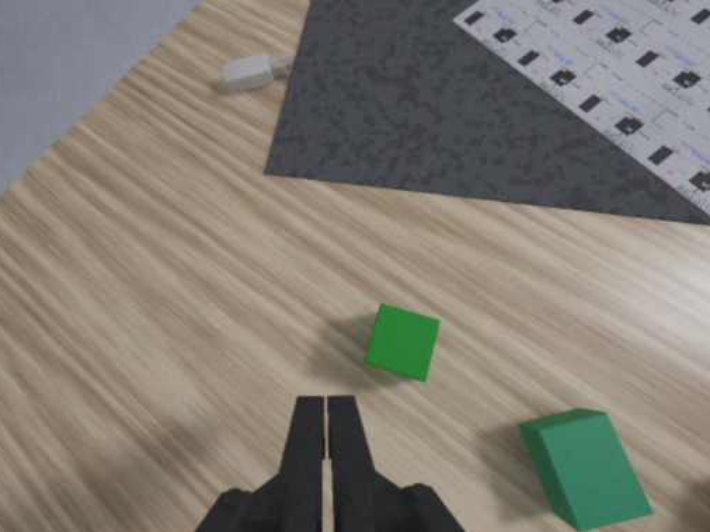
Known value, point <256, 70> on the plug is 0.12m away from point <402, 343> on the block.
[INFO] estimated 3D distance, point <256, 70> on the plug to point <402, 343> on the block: 0.12m
